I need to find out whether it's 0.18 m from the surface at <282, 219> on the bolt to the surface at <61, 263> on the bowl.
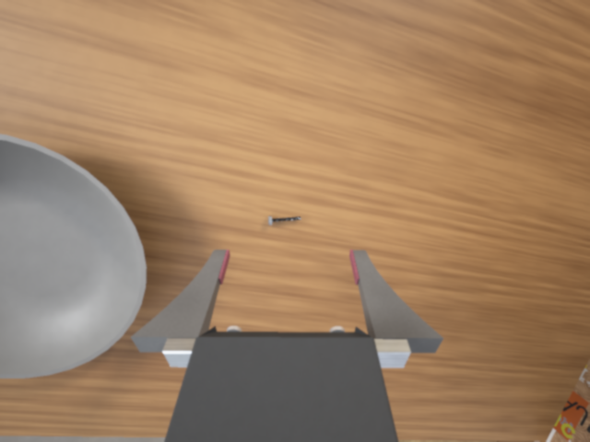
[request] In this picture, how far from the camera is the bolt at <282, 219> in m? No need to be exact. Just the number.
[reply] 0.21
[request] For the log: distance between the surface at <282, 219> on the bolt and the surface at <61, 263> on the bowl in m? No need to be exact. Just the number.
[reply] 0.16
